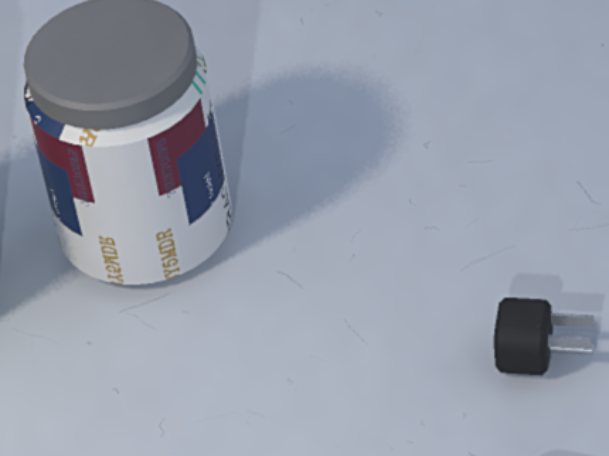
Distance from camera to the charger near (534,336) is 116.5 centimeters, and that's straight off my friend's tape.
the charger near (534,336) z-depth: 116.5 centimeters
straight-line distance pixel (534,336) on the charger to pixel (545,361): 1.7 centimeters
